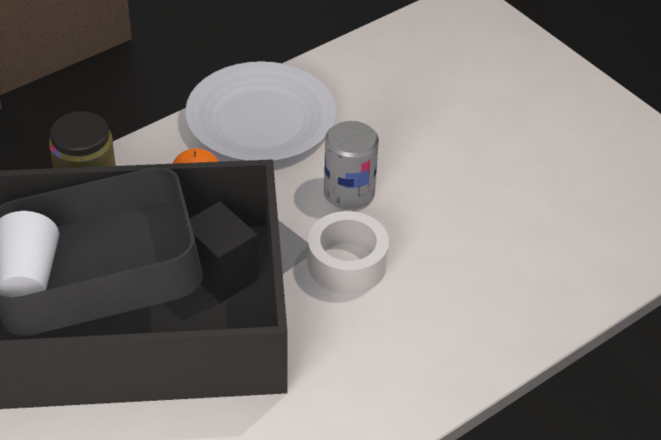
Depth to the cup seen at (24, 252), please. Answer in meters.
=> 1.61 meters
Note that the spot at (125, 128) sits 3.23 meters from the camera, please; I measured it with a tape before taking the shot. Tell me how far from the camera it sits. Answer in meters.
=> 3.23 meters
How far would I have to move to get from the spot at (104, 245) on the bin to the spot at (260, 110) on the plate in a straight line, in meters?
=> 0.42 meters
